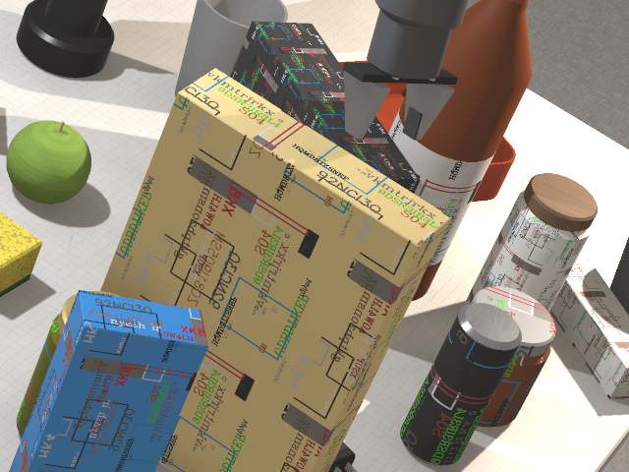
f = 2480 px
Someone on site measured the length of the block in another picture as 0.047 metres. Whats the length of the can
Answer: 0.14 metres.
